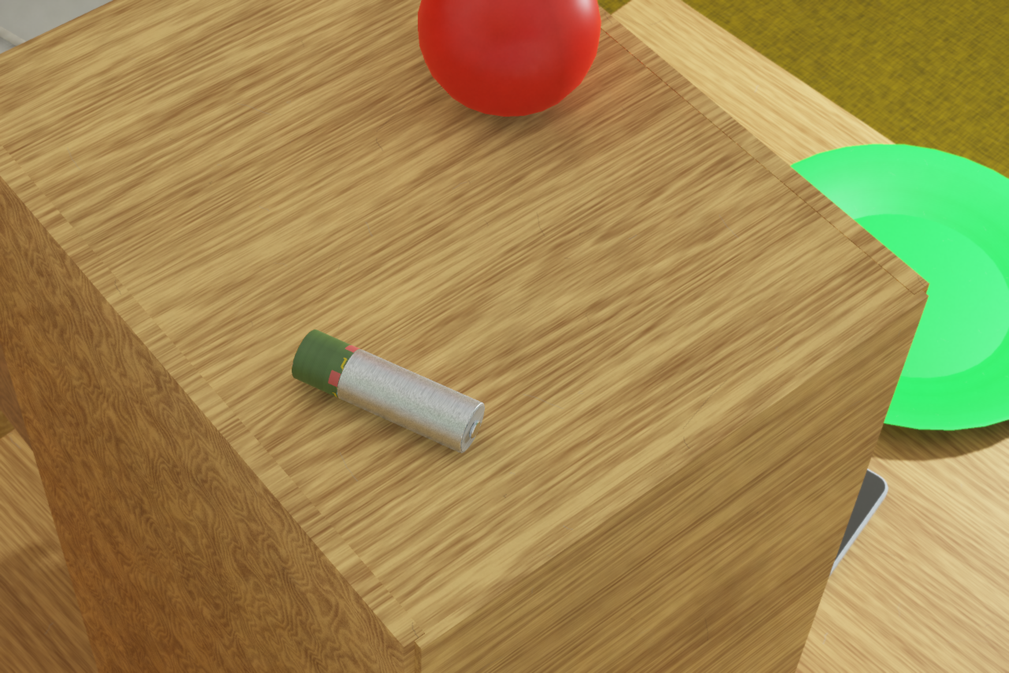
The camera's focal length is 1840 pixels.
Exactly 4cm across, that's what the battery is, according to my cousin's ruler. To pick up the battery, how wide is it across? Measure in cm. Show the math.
Actual size ~ 4.0 cm (as stated)
So the width is 4.0 cm.
